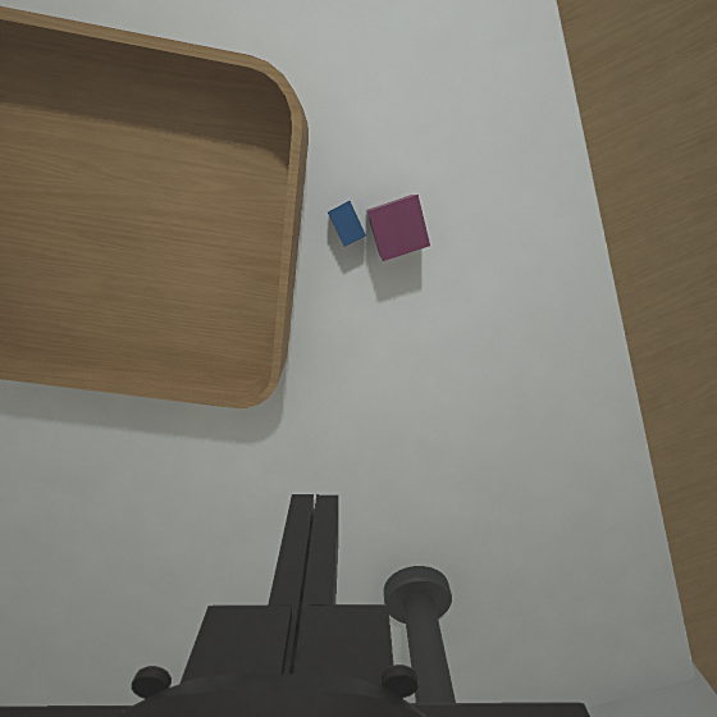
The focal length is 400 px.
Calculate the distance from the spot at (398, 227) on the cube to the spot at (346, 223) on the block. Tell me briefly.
Close to 4.5cm.
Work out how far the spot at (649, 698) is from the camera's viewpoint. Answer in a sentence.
The spot at (649, 698) sits about 63.3cm away.
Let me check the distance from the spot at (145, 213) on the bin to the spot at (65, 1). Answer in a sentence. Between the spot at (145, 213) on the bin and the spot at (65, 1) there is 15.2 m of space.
About 15.2cm, going by the photo. Is 15.2 m a typo?
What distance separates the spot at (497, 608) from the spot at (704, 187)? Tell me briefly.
132.5cm
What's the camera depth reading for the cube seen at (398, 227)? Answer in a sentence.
It's about 32.4cm away.
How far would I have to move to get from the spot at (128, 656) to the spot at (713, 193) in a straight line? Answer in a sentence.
They're about 175.9cm apart.
